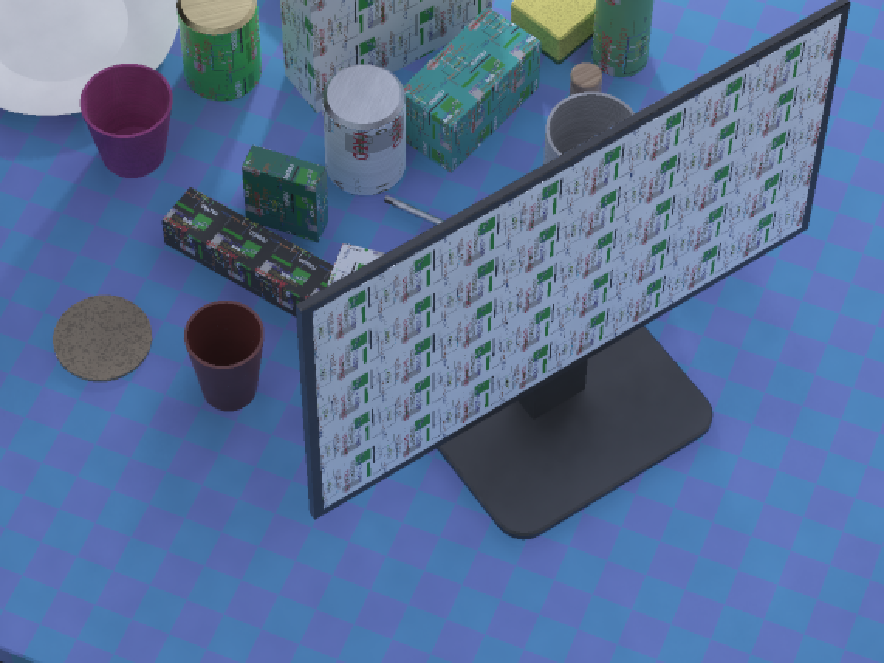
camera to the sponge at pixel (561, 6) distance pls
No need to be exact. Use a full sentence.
In camera coordinates, the sponge at pixel (561, 6) has a depth of 2.7 m.
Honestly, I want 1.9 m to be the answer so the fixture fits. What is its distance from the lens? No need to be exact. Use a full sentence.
The sponge at pixel (561, 6) sits 2.7 m from the camera.
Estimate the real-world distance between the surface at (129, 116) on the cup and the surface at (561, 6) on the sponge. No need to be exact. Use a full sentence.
A straight line from the surface at (129, 116) on the cup to the surface at (561, 6) on the sponge would be 0.4 m long.
